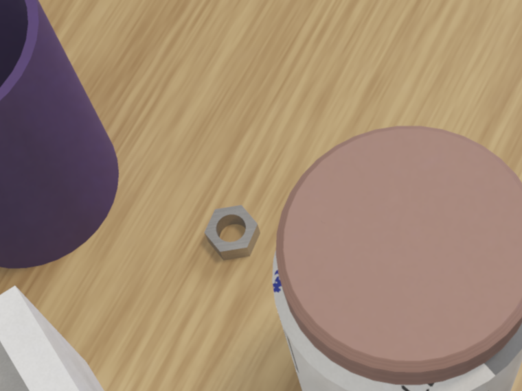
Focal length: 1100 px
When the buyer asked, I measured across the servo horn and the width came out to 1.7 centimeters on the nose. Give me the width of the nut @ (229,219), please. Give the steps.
Depth ≈ 37.6 cm
Endpoints: (206, 237), (258, 228)
Span in the image = √((258 - 206)² + (237 - 228)²) = 53 px
Real span = depth × span in the image / focal length = 37.6 × 53 / 1100 = 1.8 cm
